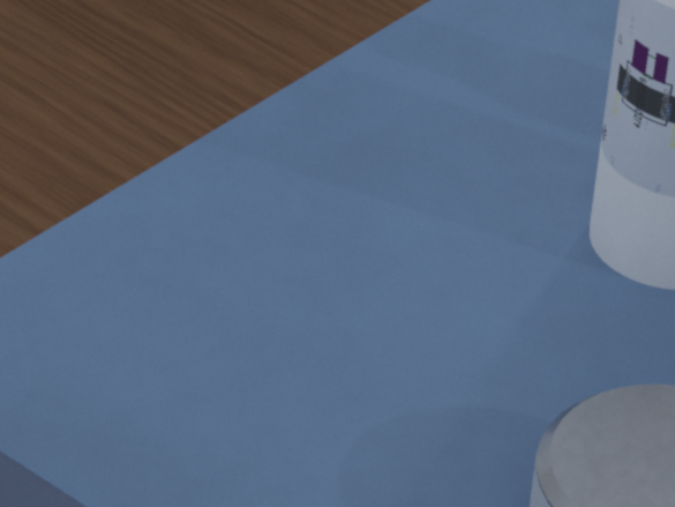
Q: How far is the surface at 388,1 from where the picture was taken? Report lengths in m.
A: 2.479m
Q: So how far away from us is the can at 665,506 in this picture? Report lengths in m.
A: 0.962m
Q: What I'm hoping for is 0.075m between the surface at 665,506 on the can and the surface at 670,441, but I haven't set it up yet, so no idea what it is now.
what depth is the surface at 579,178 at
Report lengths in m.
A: 1.157m
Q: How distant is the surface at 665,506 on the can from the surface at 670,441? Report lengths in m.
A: 0.031m
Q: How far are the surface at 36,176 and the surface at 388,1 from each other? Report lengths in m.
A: 0.363m
